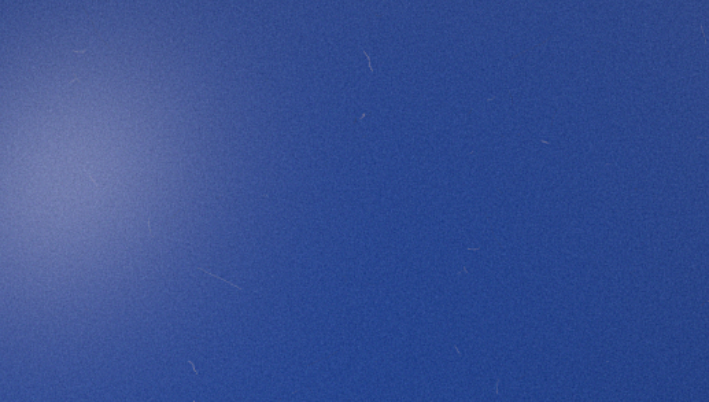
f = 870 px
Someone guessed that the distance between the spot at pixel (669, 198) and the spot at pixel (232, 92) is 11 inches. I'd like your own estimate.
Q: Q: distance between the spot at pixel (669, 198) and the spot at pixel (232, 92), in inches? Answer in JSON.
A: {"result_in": 8.6}
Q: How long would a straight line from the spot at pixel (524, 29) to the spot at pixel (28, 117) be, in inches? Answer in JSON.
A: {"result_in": 9.3}
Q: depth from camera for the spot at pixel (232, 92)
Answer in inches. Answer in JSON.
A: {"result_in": 16.3}
